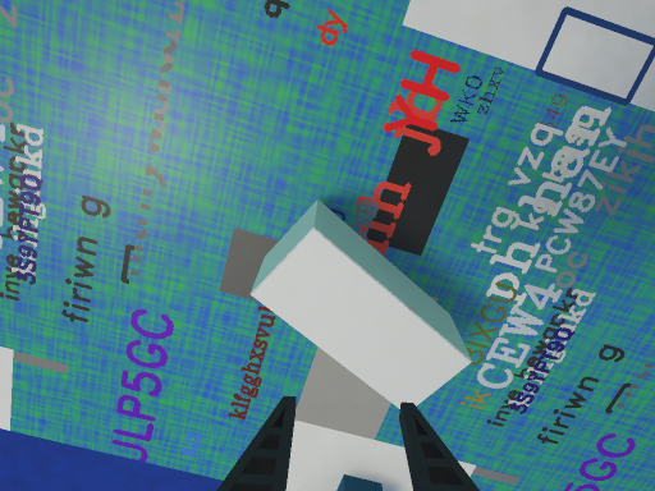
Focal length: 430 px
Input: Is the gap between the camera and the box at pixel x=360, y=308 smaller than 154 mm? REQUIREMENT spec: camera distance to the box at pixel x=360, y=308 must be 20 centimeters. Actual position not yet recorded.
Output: Nope
